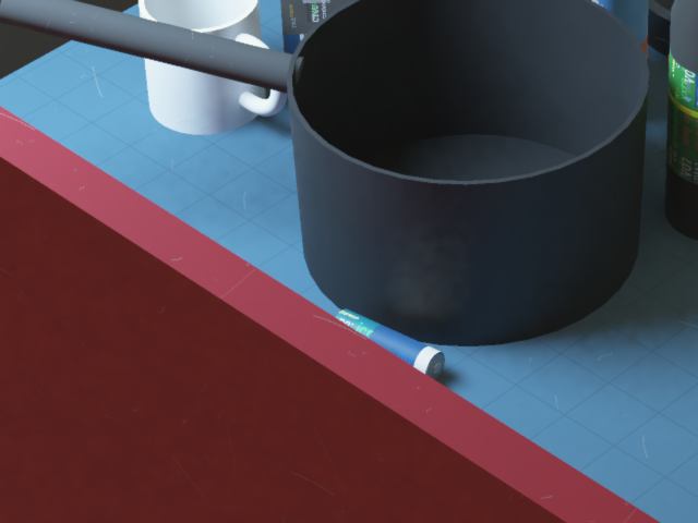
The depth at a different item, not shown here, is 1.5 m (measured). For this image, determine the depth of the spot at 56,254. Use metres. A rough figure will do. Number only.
1.09

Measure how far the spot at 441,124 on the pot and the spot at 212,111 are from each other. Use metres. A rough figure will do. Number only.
0.14

